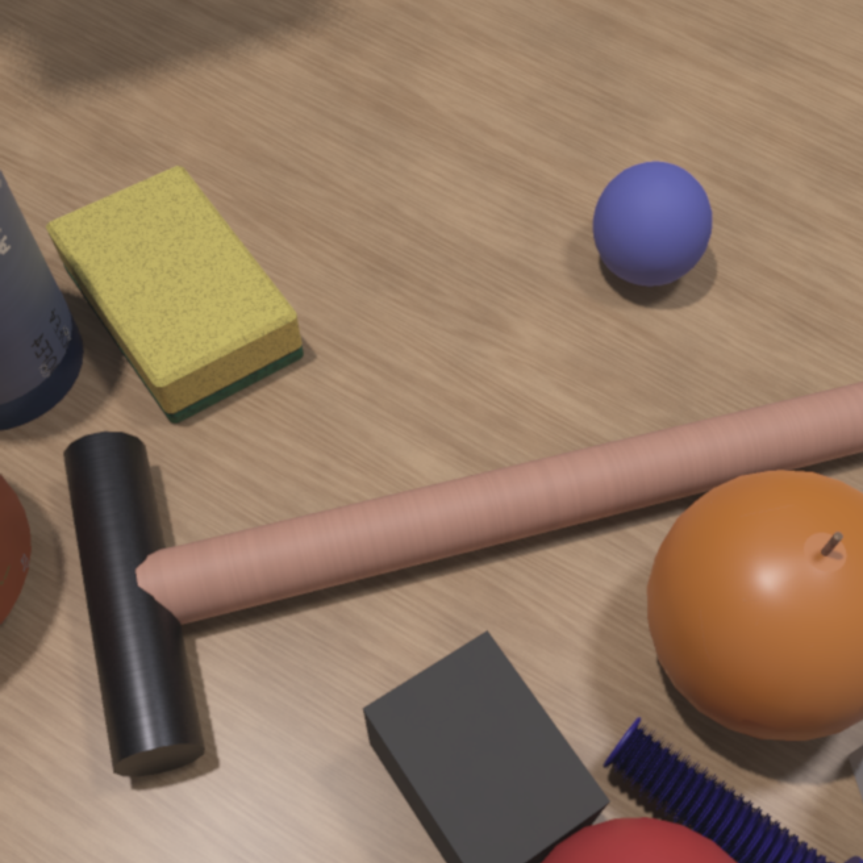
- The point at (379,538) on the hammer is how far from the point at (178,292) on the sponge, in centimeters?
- 12 cm.
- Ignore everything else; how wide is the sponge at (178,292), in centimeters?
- 5.8 cm.
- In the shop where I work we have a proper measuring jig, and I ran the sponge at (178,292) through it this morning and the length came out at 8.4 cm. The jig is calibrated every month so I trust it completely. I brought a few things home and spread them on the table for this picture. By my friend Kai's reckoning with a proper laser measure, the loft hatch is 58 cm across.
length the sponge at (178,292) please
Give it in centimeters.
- 8.4 cm.
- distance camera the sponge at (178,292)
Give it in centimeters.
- 34.9 cm.
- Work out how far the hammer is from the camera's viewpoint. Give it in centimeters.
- 31.8 cm.
